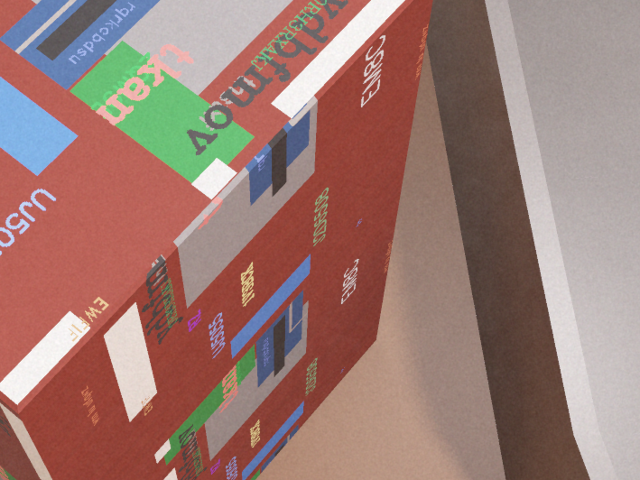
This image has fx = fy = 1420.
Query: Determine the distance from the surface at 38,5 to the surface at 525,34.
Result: About 8.6 inches.
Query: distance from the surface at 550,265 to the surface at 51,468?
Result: 4.9 inches
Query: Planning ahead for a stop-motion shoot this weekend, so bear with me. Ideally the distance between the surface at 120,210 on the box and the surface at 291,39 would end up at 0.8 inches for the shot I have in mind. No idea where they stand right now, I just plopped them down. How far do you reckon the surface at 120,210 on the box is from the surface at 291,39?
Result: Estimated: 1.6 inches.
